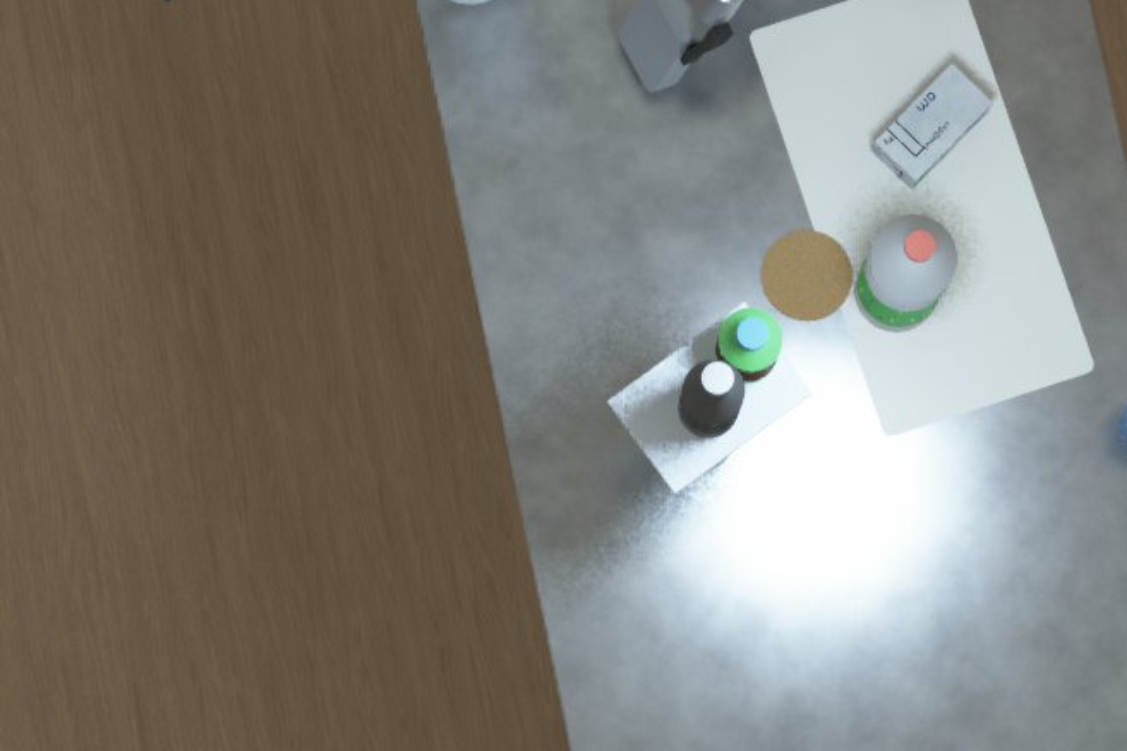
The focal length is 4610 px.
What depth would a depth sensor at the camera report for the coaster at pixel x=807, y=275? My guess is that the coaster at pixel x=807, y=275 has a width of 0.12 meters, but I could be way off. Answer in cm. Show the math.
Physical size ≈ 9.4 cm
Endpoints: (762, 275), (851, 275)
Apparent size = 851 − 762 = 89 px
Distance from the camera = focal length × physical size / apparent size = 4610 × 9.4 / 89 = 486.9 cm
